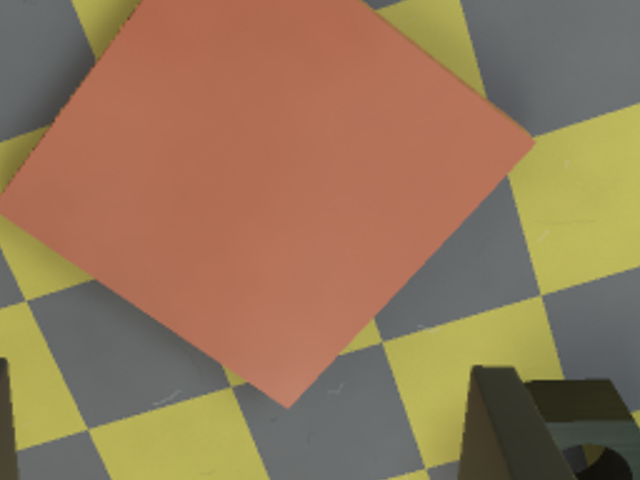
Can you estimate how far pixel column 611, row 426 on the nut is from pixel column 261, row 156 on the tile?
about 11.2 centimetres

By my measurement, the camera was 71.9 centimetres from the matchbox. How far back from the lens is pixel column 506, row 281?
about 28 centimetres

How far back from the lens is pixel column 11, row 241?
about 26.7 centimetres

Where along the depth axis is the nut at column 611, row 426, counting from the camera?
about 27.6 centimetres

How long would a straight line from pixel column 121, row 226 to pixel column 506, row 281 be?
about 10.1 centimetres

